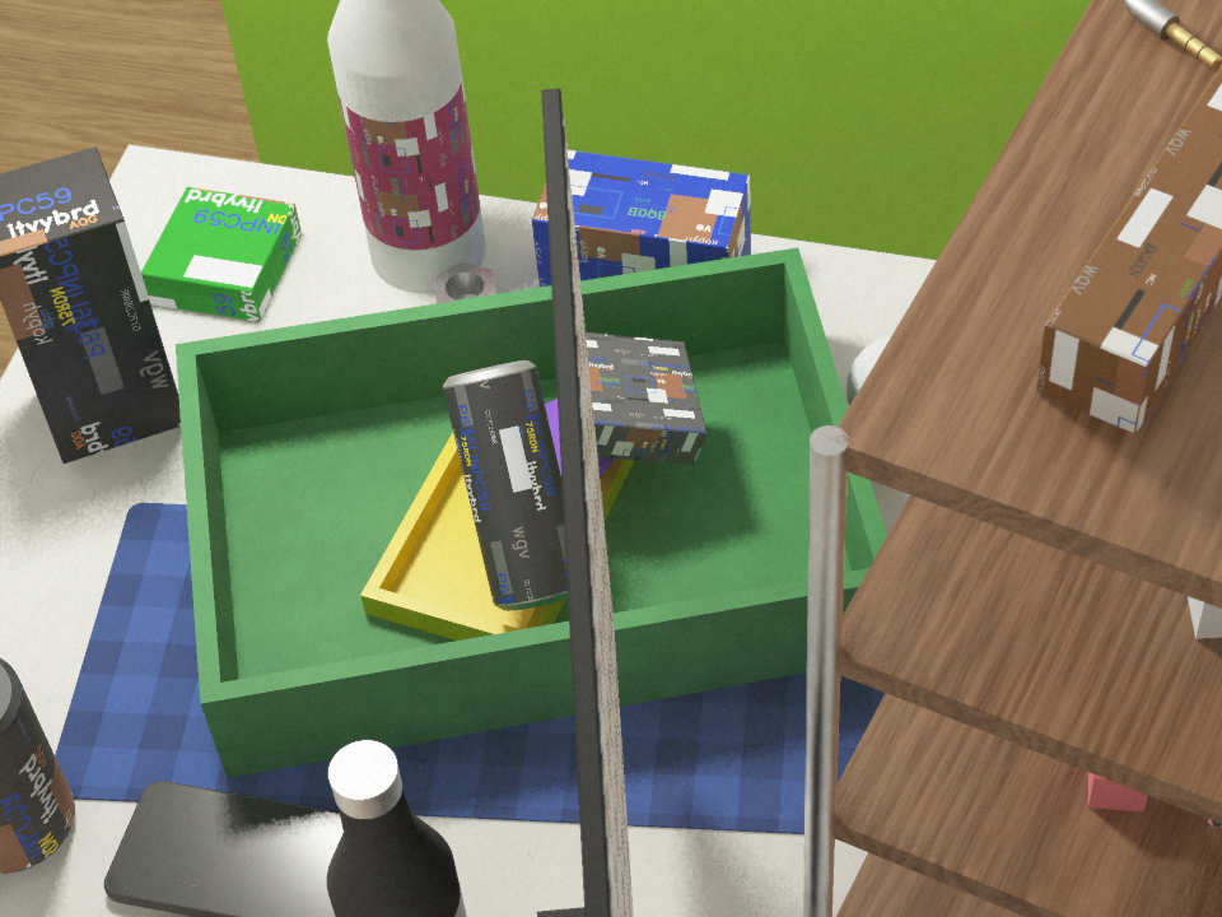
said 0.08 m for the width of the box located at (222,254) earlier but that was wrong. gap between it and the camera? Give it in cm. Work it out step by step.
True size ≈ 8.3 cm
Edges: (156, 243), (286, 264)
Size in the image = √((286 - 156)² + (264 - 243)²) = 132 px
Focal length ≈ 2320 px
Distance = focal length · true size / size in the image = 2320 · 8.3 / 132 = 145.9 cm
